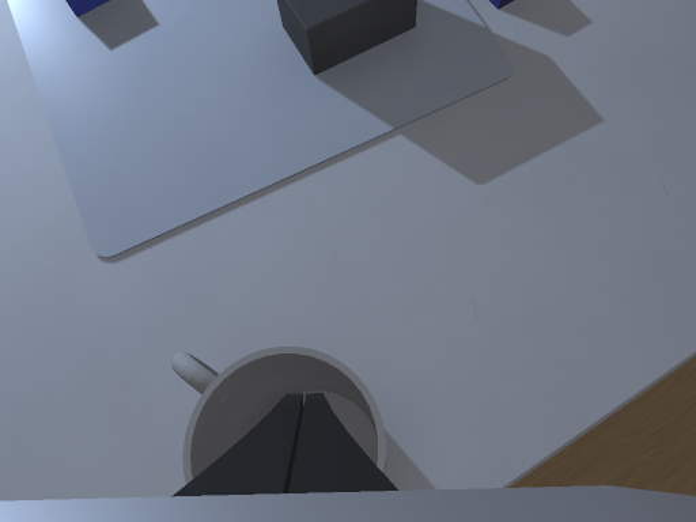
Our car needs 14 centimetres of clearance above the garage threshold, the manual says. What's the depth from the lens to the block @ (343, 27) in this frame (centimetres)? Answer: Approximately 38.9 centimetres
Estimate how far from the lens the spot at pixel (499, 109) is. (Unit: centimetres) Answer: Approximately 40.1 centimetres
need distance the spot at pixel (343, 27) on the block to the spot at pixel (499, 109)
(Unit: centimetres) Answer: Approximately 12.1 centimetres
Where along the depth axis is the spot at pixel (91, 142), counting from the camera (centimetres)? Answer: Approximately 41 centimetres
